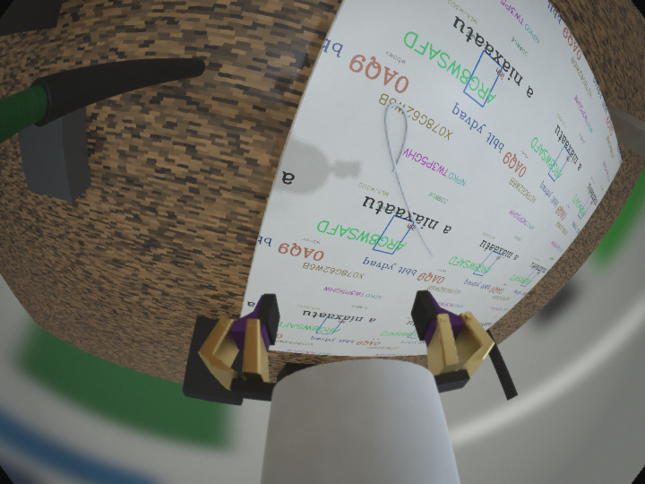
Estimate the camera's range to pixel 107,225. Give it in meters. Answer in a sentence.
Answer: The range from the camera to pixel 107,225 is 1.215 m.
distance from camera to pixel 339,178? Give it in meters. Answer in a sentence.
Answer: The range from the camera to pixel 339,178 is 0.353 m.
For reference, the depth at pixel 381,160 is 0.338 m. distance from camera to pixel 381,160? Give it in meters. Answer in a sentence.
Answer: Seen from the camera, pixel 381,160 lies at a depth of 0.338 m.
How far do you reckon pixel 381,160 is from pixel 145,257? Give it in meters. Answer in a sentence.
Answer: The vector from pixel 381,160 to pixel 145,257 has a length of 1.755 m.
